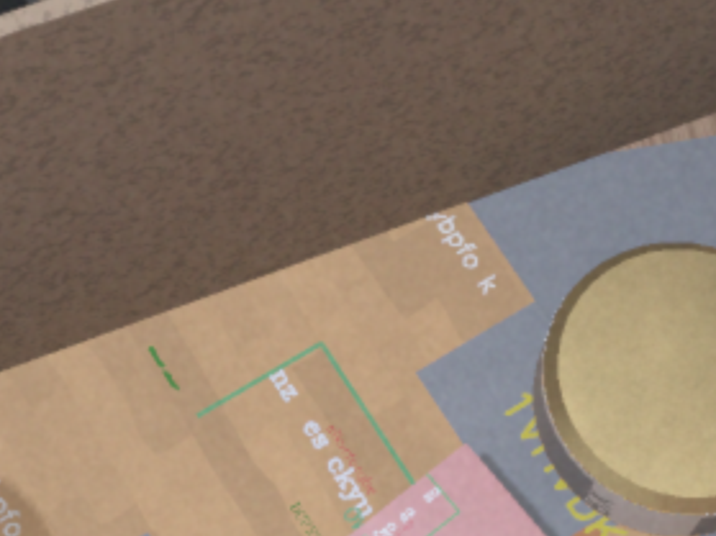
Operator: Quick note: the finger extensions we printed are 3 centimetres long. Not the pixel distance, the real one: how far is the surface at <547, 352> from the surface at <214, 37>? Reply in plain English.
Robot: About 18.1 centimetres.
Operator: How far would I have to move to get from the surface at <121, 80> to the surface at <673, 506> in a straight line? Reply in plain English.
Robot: 22.1 centimetres
